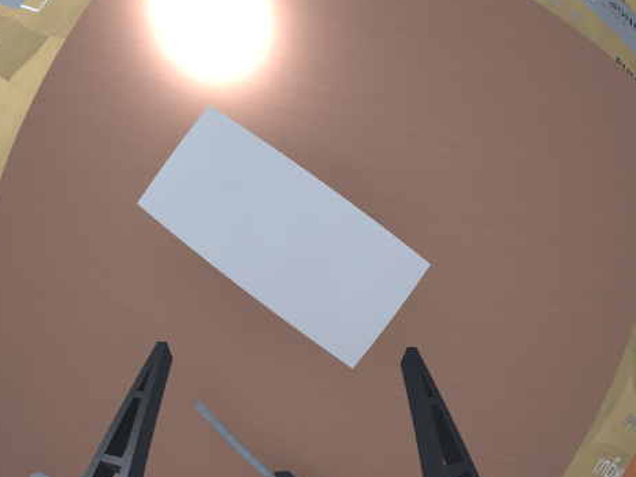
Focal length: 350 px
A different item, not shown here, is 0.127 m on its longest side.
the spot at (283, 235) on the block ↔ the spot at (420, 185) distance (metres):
0.067
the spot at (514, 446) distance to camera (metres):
0.125
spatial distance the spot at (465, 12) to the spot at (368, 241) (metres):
0.132
